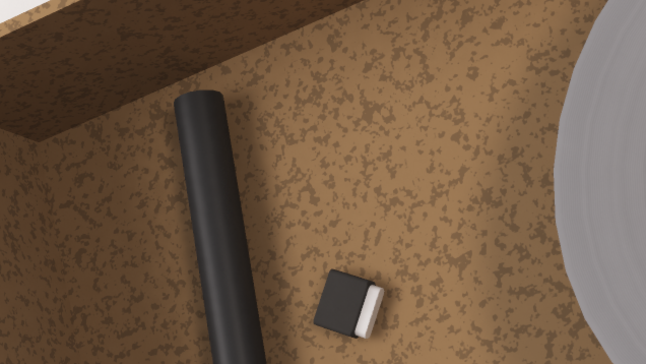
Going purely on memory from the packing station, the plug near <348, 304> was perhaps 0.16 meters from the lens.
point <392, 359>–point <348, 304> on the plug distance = 0.03 meters.
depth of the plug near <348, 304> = 0.85 meters.
